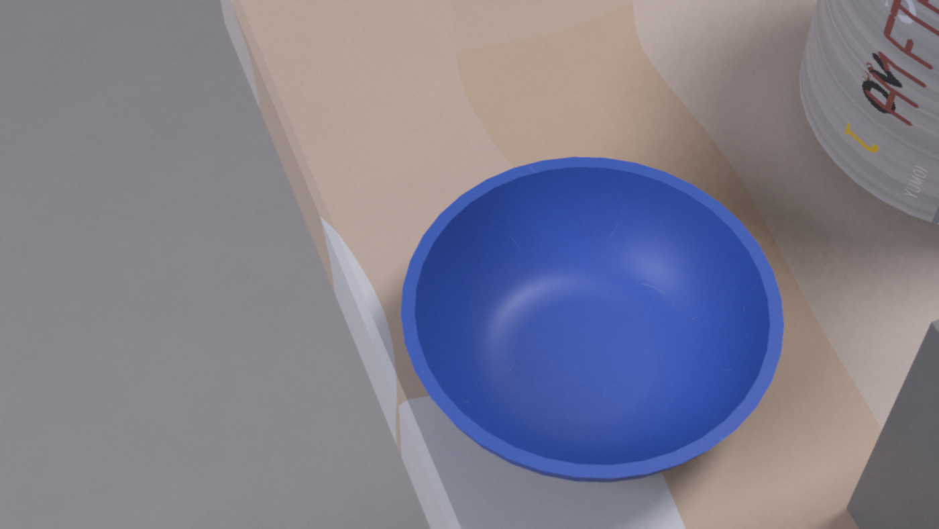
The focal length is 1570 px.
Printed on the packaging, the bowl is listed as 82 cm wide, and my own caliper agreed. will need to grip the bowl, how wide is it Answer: About 82 mm, going by the photo. Is 82 cm a typo?
